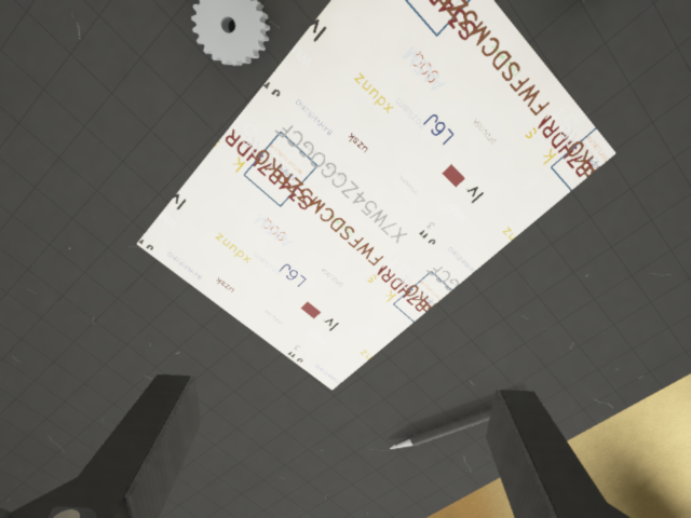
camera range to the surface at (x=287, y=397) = 399 mm
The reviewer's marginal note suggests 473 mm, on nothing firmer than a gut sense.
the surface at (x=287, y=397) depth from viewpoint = 399 mm
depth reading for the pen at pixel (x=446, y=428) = 399 mm
